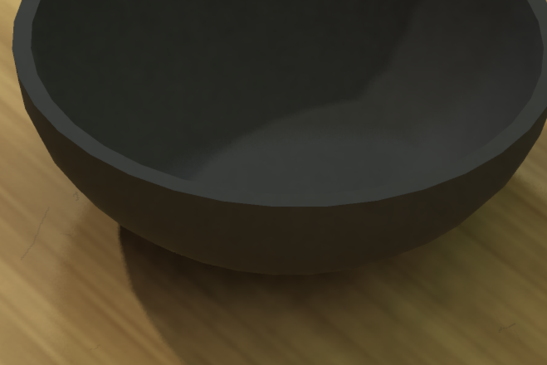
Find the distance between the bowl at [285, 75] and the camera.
472 millimetres.
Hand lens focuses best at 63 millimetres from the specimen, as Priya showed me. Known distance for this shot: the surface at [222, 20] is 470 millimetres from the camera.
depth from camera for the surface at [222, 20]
Based on your figure, 470 millimetres.
